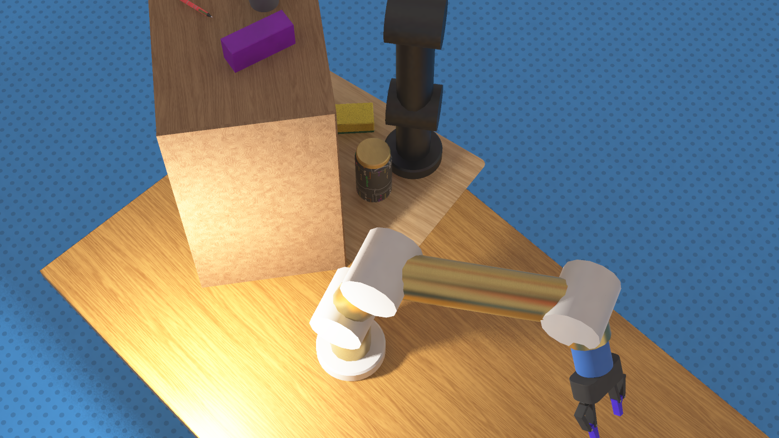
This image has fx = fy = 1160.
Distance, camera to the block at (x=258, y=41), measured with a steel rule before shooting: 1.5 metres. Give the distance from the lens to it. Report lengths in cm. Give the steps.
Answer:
Depth ~ 150.0 cm (your figure)
There's nothing to calculate: the depth is 150.0 cm.
